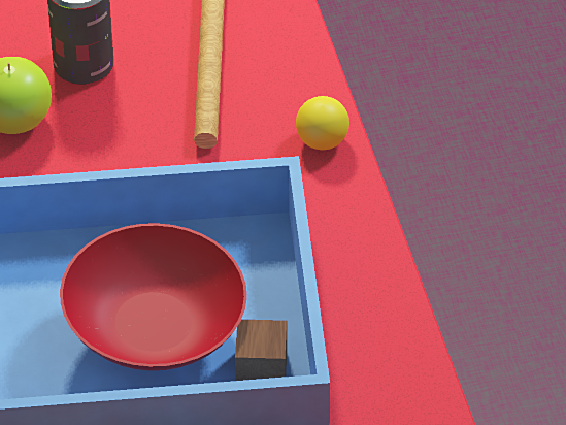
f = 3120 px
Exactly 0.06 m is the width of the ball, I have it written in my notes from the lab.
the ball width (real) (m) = 0.06
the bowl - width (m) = 0.2
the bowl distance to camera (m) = 3.42
